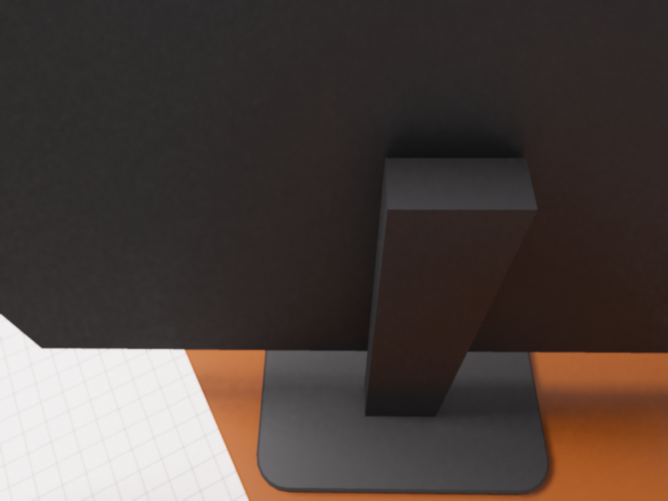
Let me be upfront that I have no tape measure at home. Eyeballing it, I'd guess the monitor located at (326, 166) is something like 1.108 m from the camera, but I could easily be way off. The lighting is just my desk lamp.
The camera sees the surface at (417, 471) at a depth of 0.41 m.
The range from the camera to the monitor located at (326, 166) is 0.225 m.
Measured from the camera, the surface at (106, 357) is 1.262 m away.
